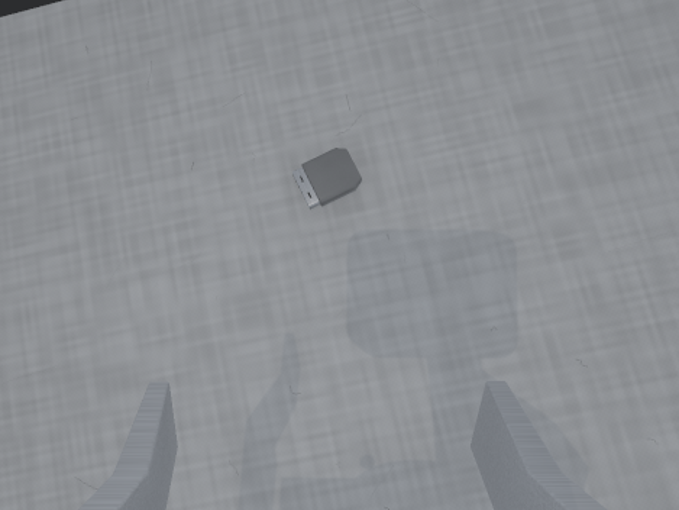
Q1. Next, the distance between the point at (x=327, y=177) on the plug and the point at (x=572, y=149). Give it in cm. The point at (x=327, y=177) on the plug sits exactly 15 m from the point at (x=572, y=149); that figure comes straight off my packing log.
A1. About 15 cm, going by the photo. Is 15 m a typo?

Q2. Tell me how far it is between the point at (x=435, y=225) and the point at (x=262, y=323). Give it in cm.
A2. It comes to 12 cm.

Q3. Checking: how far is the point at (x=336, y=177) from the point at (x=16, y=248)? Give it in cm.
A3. That's roughly 22 cm.

